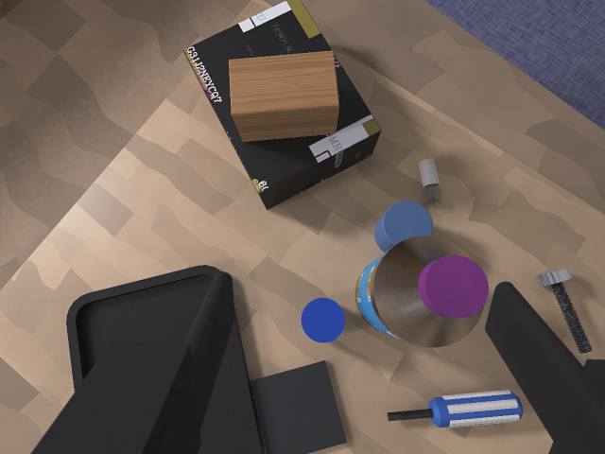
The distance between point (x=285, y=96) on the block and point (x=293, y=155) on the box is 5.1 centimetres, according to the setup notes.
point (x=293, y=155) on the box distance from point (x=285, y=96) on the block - 5.1 centimetres
